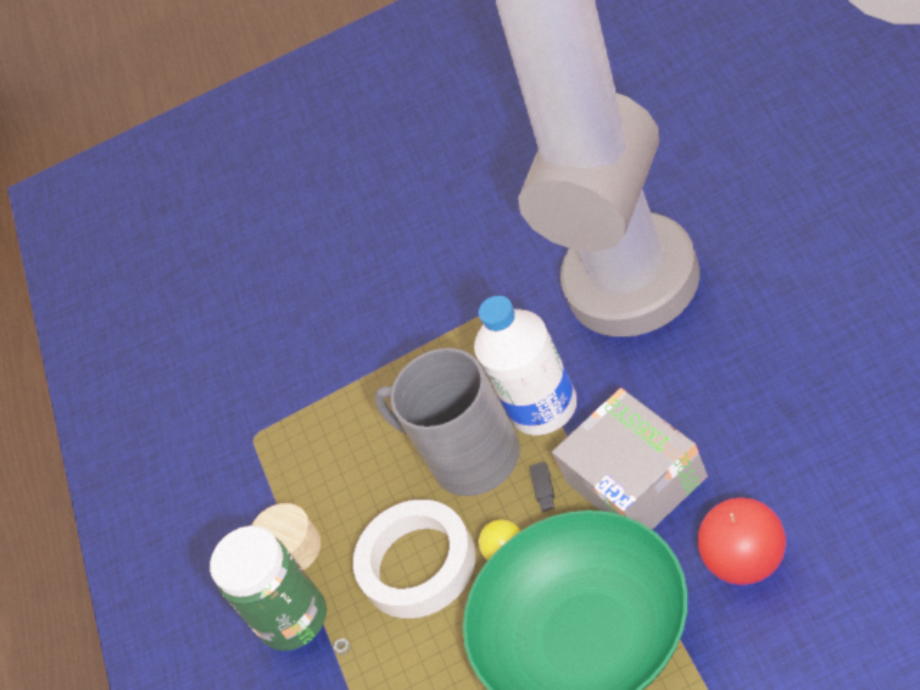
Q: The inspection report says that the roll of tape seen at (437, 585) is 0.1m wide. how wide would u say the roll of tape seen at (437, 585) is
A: 0.1m.
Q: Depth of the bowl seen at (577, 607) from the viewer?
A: 1.48m.
